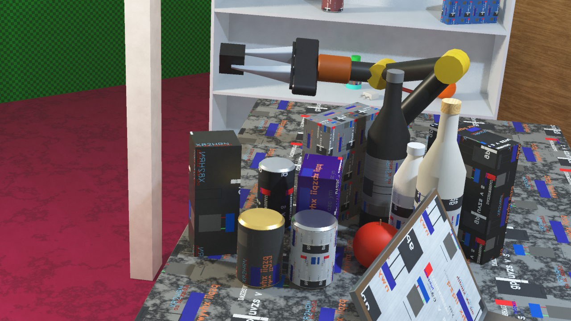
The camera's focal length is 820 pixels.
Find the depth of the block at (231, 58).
roughly 1.66 m
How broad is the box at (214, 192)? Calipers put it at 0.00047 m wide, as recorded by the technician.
Roughly 0.09 m. The 0.00047 m figure must have the wrong number or unit.
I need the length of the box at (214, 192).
roughly 0.21 m
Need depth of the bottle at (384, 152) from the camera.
roughly 1.43 m
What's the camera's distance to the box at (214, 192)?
roughly 1.35 m
